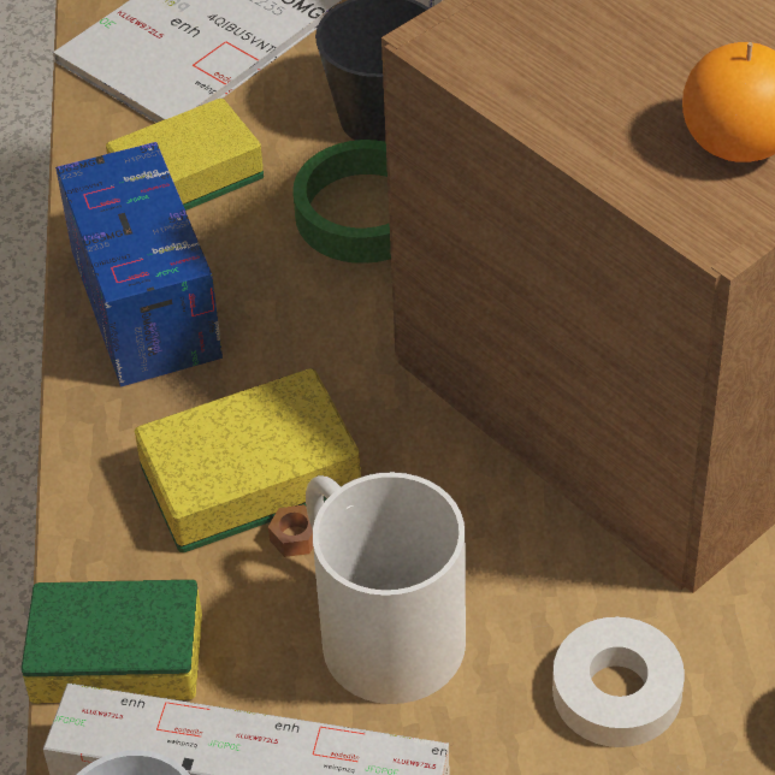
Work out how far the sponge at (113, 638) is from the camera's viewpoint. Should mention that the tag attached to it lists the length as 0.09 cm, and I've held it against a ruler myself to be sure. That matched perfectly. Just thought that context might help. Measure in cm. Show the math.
0.09 cm can't be right, so I'll go by the picture.
Real size ≈ 9.4 cm
Edge pixels: (25, 642), (198, 639)
Size in pixels = √((198 − 25)² + (642 − 639)²) = 173 px
Focal length ≈ 2160 px
Distance = focal length × real size ÷ size in pixels = 2160 × 9.4 ÷ 173 = 117.4 cm
